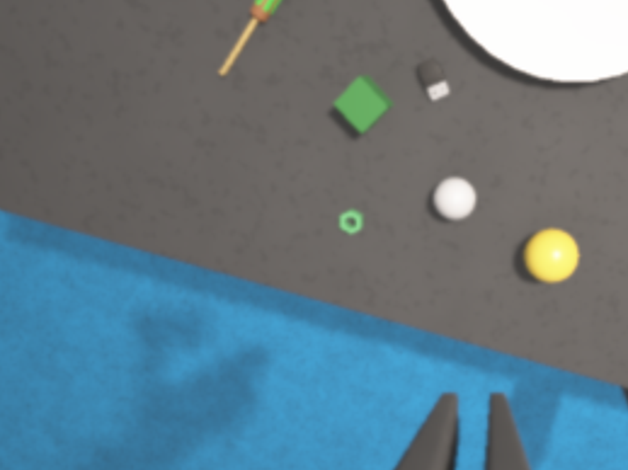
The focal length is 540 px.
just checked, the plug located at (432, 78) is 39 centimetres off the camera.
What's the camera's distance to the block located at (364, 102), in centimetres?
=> Depth: 39 centimetres.
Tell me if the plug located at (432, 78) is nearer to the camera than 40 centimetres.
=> yes
